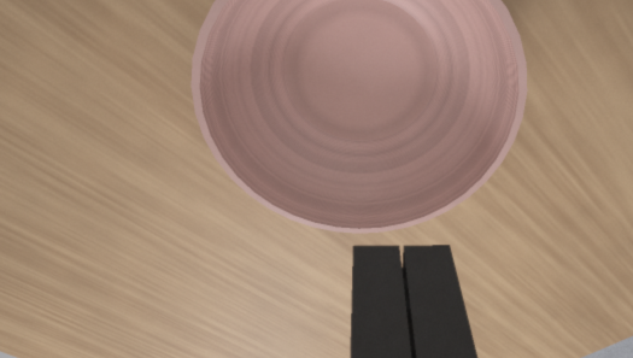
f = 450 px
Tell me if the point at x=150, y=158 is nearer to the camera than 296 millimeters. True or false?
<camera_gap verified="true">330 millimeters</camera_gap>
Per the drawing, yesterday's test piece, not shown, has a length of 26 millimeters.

false

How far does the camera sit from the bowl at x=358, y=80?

274 millimeters from the camera.

